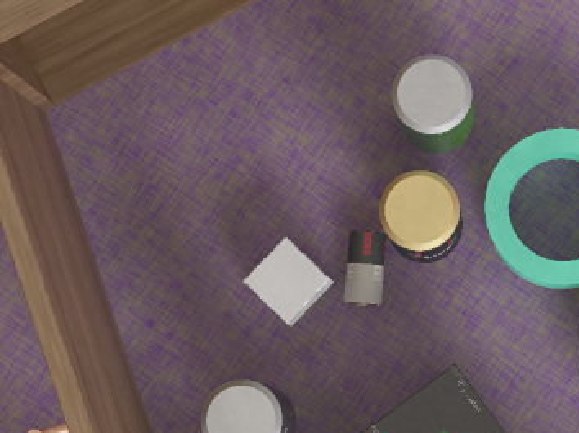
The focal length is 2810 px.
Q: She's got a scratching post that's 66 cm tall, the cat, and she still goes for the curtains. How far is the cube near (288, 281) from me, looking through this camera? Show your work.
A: Real size ≈ 4.6 cm
Edges: (264, 258), (312, 305)
Size in pixels = √((312 − 264)² + (305 − 258)²) = 67 px
Distance from the camera = focal length × real size ÷ size in pixels = 2810 × 4.6 ÷ 67 = 192.9 cm
